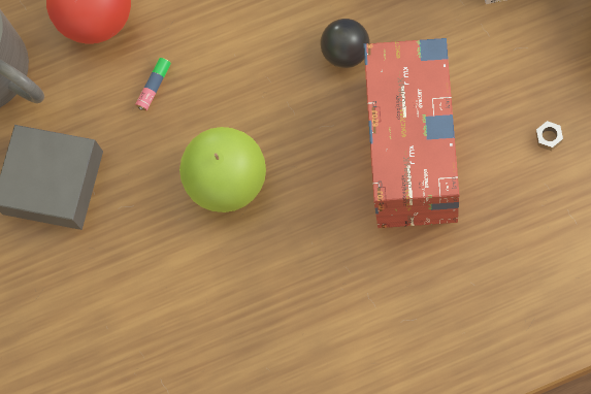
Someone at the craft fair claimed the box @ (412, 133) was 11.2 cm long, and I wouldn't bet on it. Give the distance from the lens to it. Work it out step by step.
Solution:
Physical span ≈ 14.2 cm
Endpoints: (405, 42), (418, 224)
Span in pixels = sqrt((418 - 405)^2 + (224 - 42)^2) = 182 px
Focal length ≈ 1530 px
Depth = focal length * physical span / span in pixels = 1530 * 14.2 / 182 = 119.4 cm
